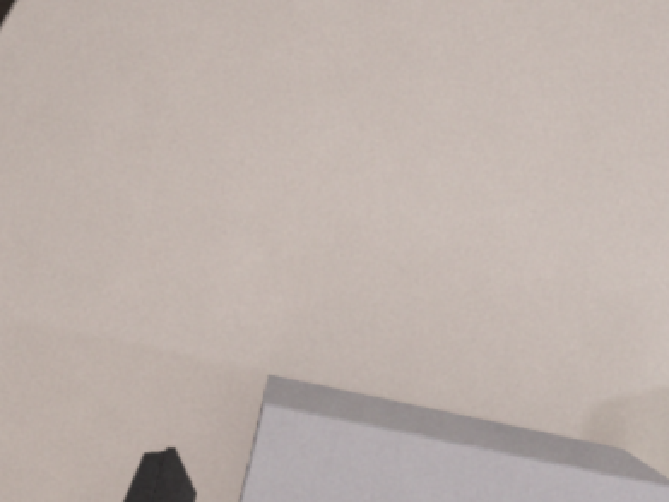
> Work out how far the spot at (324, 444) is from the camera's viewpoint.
22.5 centimetres
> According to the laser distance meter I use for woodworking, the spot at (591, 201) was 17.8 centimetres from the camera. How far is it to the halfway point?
8.9 centimetres
